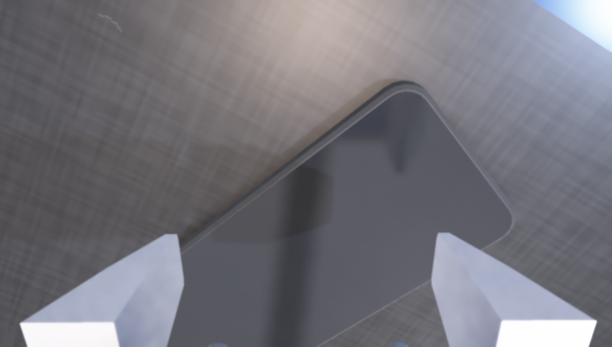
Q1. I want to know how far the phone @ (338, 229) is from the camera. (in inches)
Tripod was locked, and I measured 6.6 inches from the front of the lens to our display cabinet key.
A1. 7.1 inches

